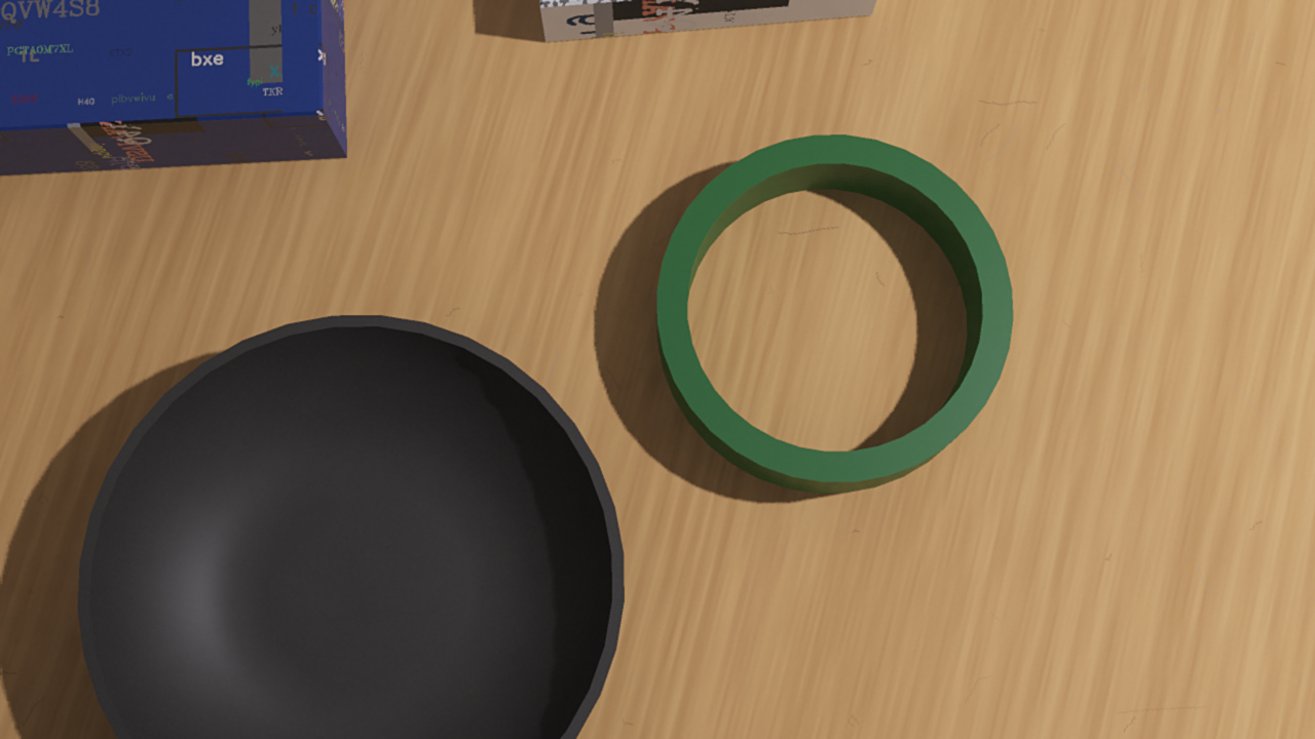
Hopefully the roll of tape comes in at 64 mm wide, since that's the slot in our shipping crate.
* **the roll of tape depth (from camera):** 483 mm
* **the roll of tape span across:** 91 mm
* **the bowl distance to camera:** 476 mm
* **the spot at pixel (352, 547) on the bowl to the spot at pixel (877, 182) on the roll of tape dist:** 169 mm
